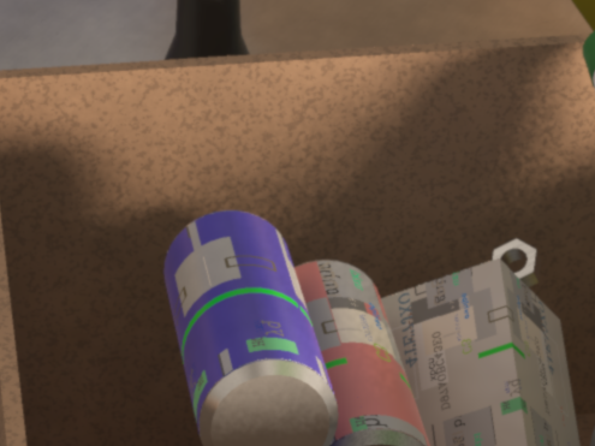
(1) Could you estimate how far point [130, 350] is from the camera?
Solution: It's 123 cm away.
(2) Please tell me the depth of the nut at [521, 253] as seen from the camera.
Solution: 115.2 cm from the camera.
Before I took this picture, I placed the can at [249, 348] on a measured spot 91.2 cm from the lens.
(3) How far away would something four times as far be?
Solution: Going by the figure you gave, it's 364.8 cm.
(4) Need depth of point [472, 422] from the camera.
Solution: That's 101.7 cm.
